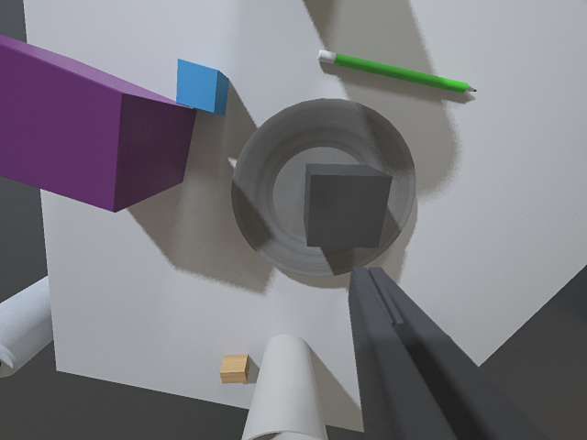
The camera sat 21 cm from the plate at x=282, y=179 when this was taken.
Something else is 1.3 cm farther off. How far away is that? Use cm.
22.3
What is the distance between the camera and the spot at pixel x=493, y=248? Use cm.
24.6
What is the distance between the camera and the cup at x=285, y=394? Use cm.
22
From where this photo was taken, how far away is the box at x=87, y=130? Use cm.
11.3
